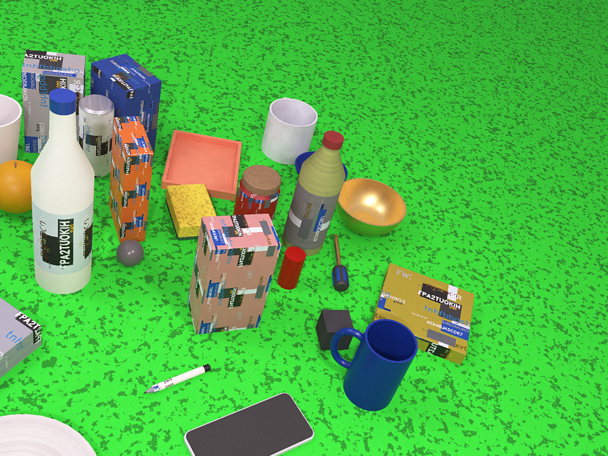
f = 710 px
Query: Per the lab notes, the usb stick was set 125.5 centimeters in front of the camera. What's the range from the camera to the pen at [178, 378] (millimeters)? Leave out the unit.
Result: 914
